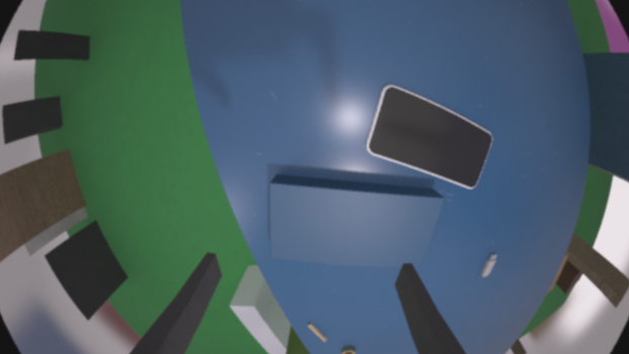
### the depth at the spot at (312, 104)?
0.203 metres.

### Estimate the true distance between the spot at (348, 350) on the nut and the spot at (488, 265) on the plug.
0.296 metres.

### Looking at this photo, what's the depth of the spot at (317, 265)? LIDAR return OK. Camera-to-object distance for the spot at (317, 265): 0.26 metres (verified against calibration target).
0.26 metres.

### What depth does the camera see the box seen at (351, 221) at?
0.205 metres.

